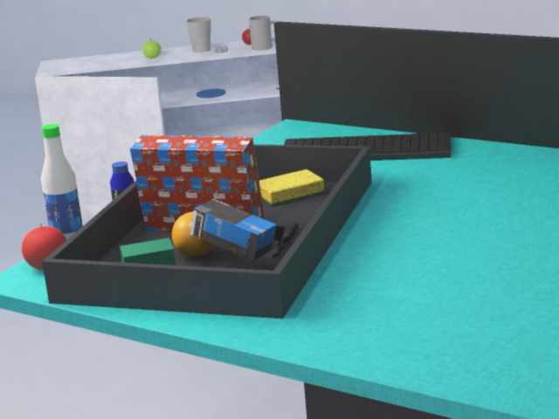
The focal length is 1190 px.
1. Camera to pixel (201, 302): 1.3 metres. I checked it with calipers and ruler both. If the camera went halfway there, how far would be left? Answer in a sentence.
Going by the figure you gave, it's 0.65 metres.
